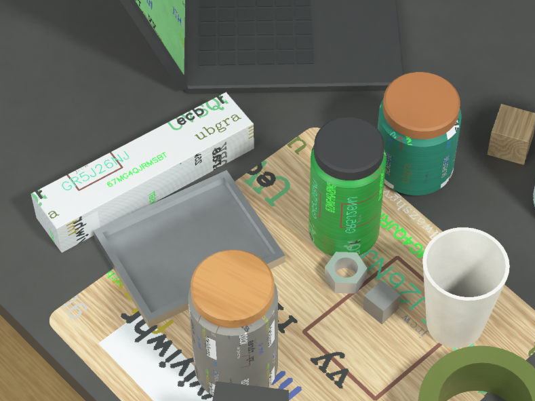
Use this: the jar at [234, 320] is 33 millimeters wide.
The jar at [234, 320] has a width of 33 millimeters.
